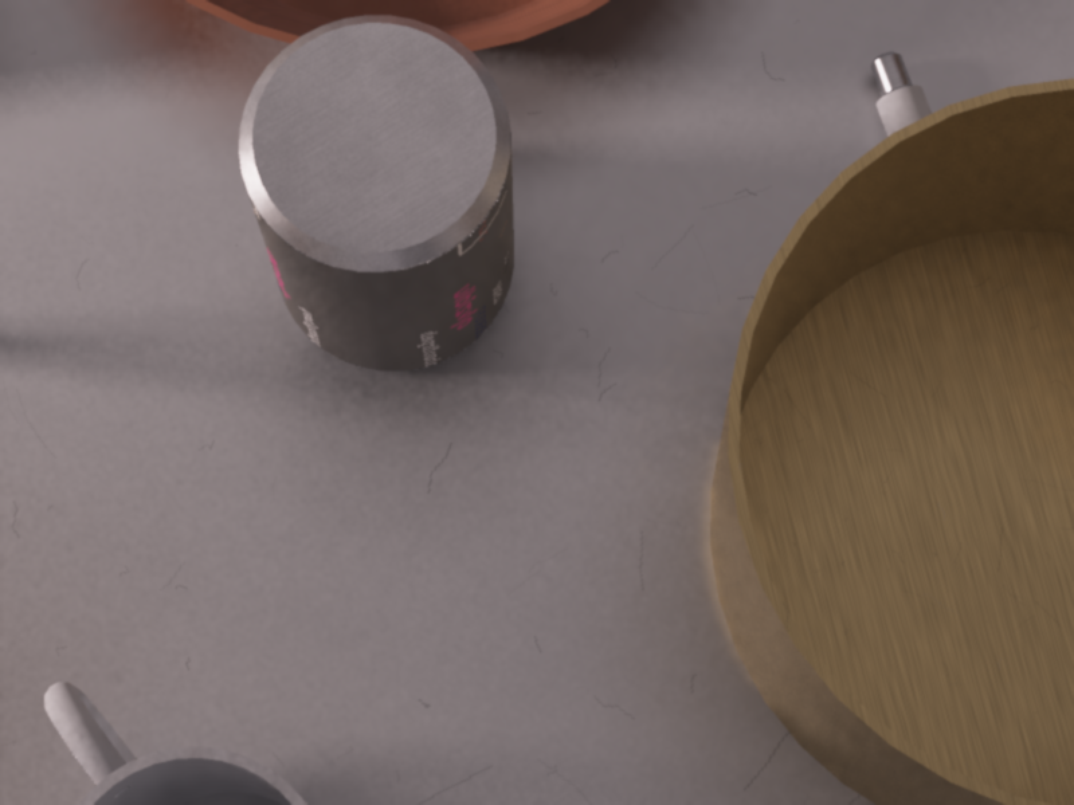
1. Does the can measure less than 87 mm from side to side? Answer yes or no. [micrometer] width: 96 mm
No
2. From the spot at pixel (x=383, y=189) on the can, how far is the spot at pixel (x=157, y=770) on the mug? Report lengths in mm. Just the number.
225
